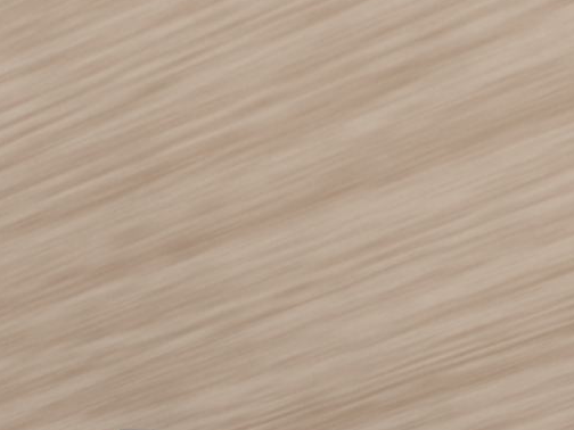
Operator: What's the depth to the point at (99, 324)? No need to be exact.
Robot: 6 in
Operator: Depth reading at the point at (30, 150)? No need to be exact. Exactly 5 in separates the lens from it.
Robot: 5 in
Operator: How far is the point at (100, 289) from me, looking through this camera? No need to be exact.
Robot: 5 in
